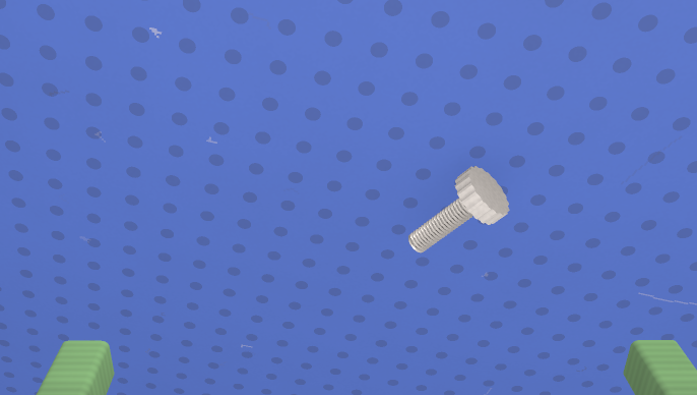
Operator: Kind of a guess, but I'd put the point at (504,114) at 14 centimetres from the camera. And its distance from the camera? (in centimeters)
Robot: around 13.2 centimetres
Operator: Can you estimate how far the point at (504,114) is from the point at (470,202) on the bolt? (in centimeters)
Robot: around 1.8 centimetres
